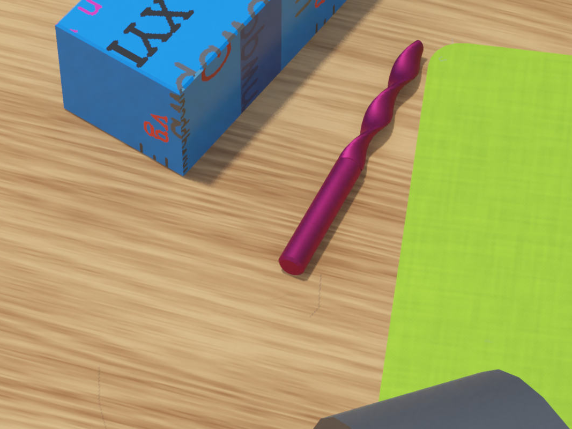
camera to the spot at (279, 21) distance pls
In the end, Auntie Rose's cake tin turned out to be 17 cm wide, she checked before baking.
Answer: approximately 73.4 cm
